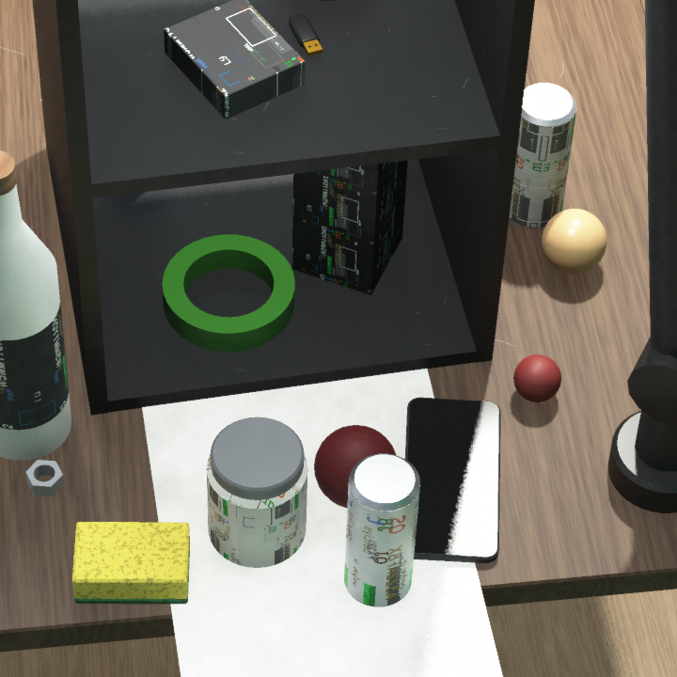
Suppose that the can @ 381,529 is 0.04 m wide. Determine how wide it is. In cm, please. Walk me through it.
True size ≈ 4.0 cm, as given
Answer: 4.0 cm
